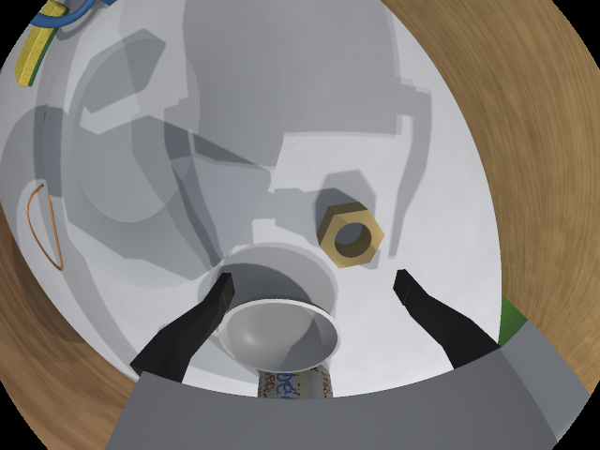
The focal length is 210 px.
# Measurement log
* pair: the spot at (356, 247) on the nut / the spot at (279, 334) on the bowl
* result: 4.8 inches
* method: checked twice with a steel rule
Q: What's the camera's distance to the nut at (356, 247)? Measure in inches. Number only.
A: 6.2
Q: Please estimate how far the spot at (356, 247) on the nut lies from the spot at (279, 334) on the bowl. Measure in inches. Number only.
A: 4.8
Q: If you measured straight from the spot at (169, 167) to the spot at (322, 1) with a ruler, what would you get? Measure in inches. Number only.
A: 7.1
